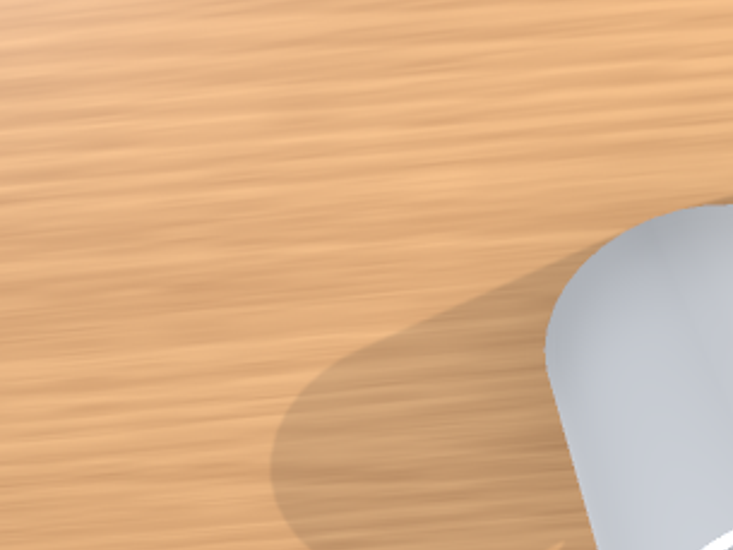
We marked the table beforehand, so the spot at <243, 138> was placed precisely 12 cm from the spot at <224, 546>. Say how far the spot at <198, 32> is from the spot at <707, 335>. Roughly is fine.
12 cm
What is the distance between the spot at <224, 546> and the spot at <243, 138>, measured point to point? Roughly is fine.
No need to estimate: it's 12 cm.
